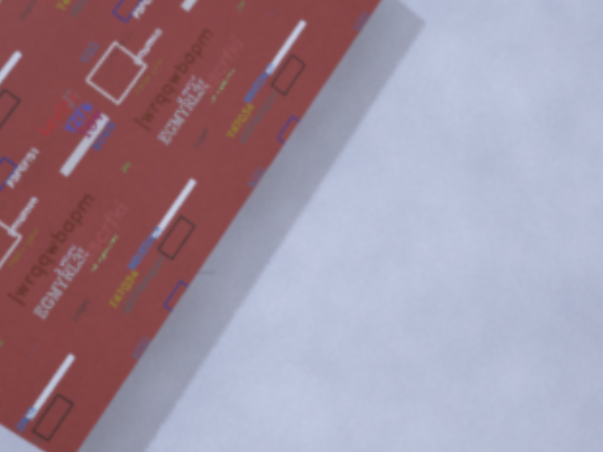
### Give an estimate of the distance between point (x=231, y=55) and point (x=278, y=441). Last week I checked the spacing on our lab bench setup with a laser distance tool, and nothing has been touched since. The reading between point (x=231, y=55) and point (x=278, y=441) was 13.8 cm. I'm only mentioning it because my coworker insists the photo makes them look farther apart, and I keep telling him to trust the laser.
13.8 cm

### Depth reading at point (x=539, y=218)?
33 cm

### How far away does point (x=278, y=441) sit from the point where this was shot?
28.9 cm

